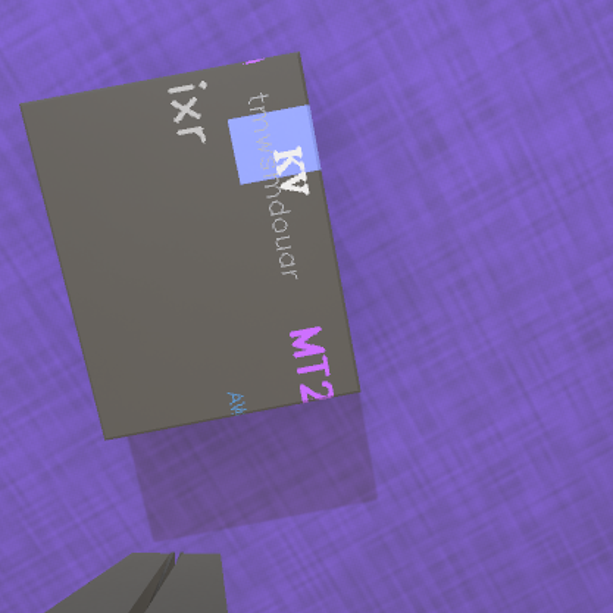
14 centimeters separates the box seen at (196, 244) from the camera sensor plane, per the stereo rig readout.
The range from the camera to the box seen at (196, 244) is 14 centimeters.
